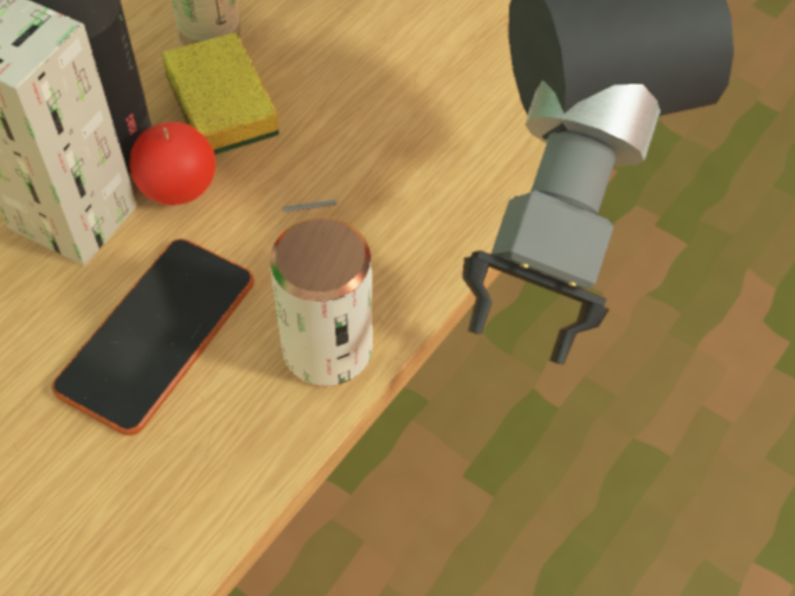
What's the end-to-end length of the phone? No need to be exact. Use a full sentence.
The span of the phone along its longest direction is 16 cm.
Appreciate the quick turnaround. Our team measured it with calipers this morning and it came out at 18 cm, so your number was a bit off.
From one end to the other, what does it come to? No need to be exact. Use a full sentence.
The span of the phone along its longest direction is 18 cm.
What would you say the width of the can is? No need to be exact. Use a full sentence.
Edge to edge, the can spans 7 cm.
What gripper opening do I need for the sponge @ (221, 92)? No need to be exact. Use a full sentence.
Width-wise, the sponge @ (221, 92) comes in at 8 cm.
